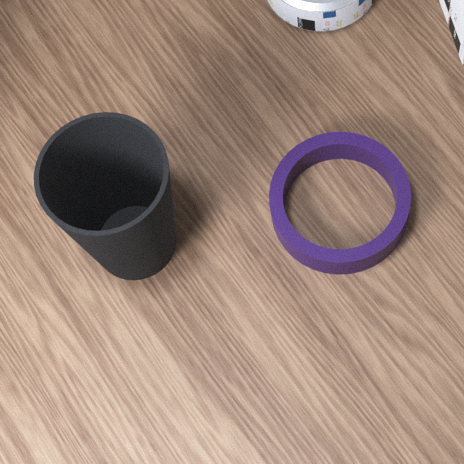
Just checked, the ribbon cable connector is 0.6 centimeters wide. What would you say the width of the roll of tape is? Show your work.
Depth ≈ 72.9 cm
Endpoints: (269, 203), (410, 203)
Size in the image = 410 - 269 = 141 px
Focal length ≈ 1100 px
True size = depth * size in the image / focal length = 72.9 * 141 / 1100 = 9.3 cm
